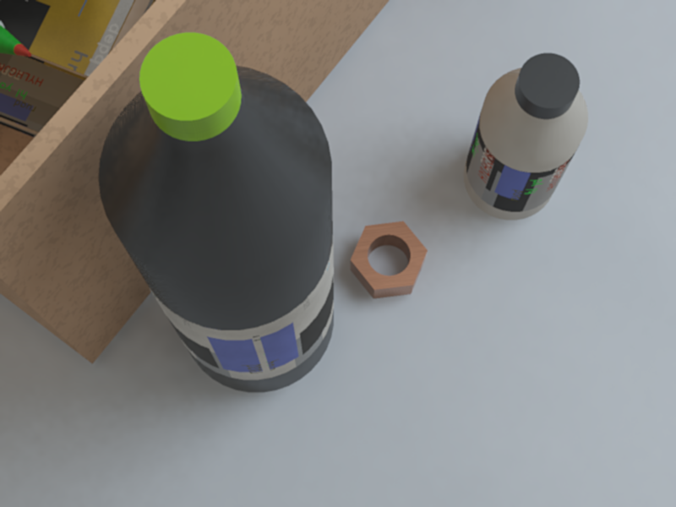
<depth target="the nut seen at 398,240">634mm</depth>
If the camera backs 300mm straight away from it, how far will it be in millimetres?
934
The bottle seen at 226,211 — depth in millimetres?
377
